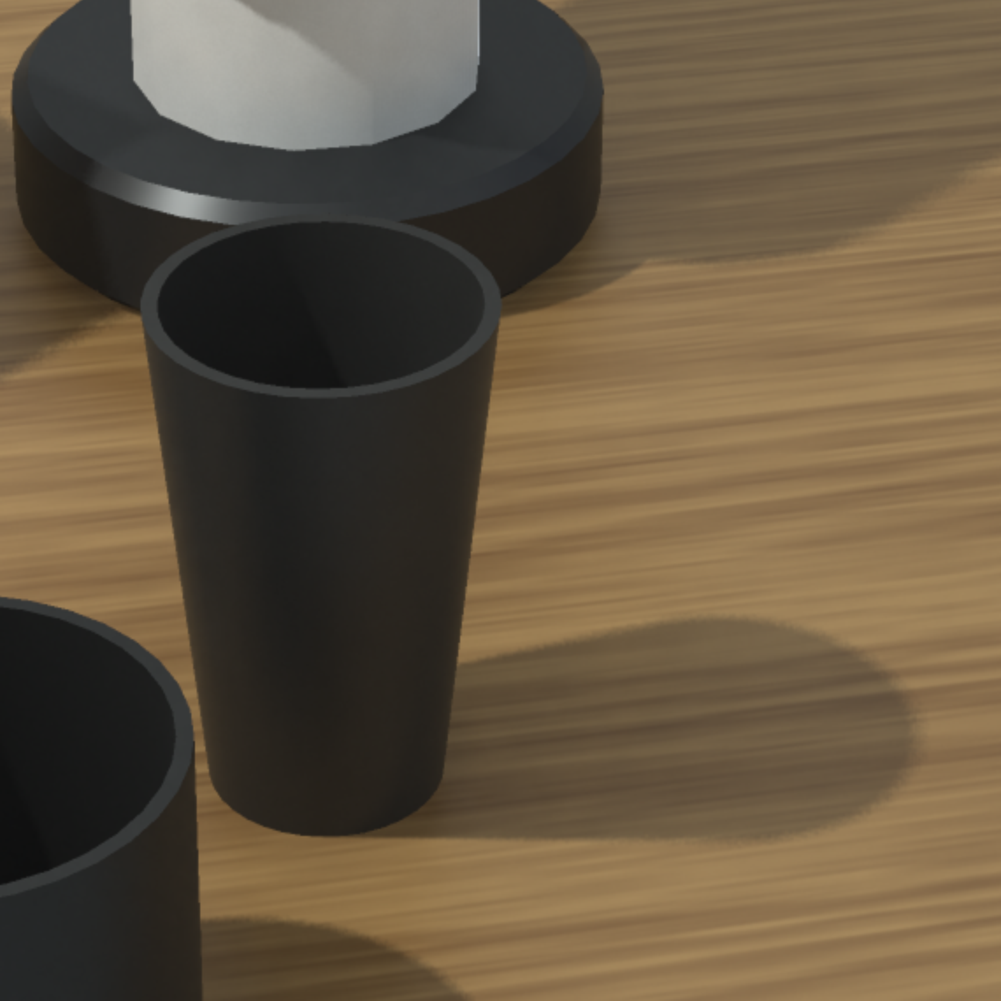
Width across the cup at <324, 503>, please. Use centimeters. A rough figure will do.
approx. 6 centimeters
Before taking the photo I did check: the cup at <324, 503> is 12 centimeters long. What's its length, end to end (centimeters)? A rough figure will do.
12 centimeters
